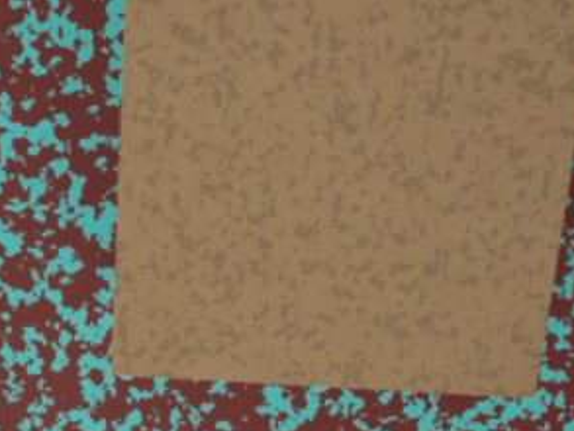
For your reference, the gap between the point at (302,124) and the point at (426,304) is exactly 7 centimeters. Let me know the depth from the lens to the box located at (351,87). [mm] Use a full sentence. The camera sees the box located at (351,87) at a depth of 240 mm.
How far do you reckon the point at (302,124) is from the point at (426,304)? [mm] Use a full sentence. The Euclidean distance from the point at (302,124) to the point at (426,304) measures 70 mm.
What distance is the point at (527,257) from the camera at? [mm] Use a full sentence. The distance from the camera to the point at (527,257) is 256 mm.
